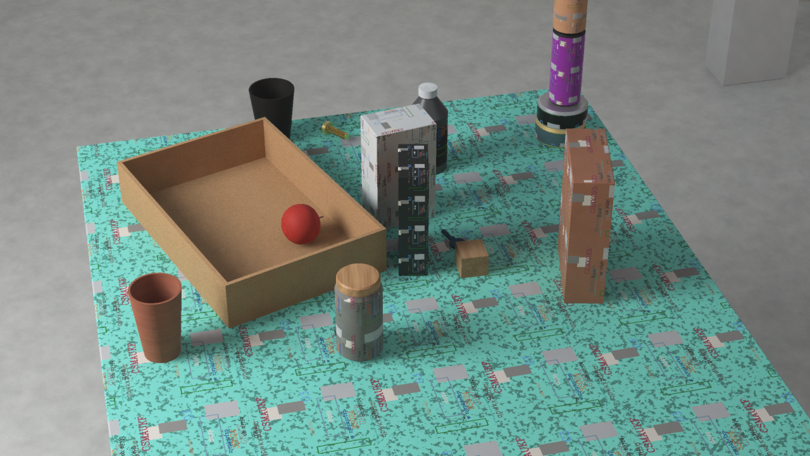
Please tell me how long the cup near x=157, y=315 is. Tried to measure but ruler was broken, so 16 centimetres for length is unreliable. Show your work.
Distance from the camera ≈ 197.3 cm
Opposite edges: (154, 272), (154, 362)
Span in pixels = 362 − 272 = 90 px
Focal length ≈ 1450 px
Physical span = distance from the camera × span in pixels / focal length = 197.3 × 90 / 1450 = 12.2 cm
